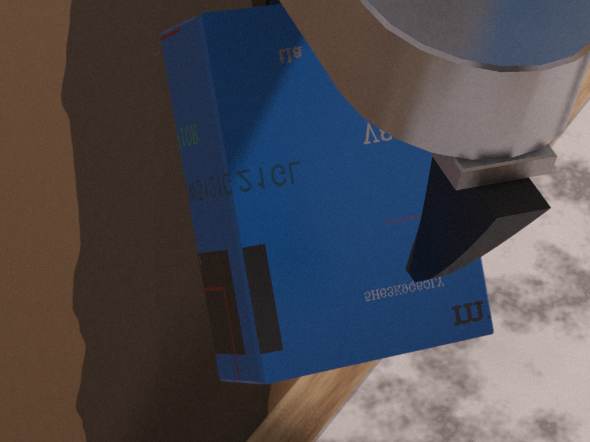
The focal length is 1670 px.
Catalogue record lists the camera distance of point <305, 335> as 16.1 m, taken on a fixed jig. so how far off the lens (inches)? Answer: That 16.1 m doesn't fit this picture. I'd estimate 16.1 in.
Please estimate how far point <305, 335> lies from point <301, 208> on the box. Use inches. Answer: 1.2 in
